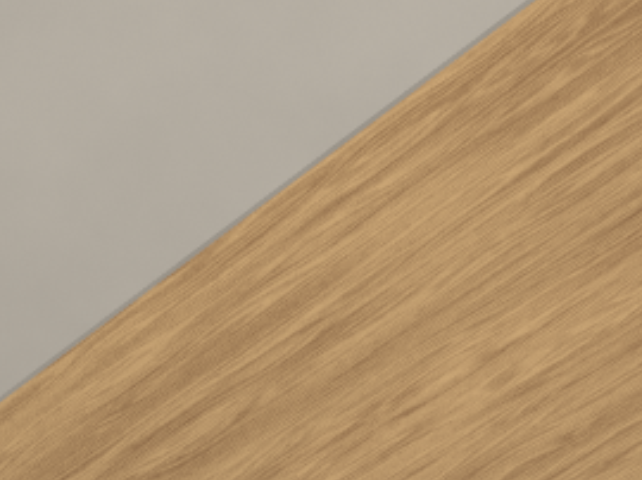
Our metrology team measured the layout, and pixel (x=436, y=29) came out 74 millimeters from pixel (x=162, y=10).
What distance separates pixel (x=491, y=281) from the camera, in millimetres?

1081

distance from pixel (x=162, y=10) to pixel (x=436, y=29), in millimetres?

74

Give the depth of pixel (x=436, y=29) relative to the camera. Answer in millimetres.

248

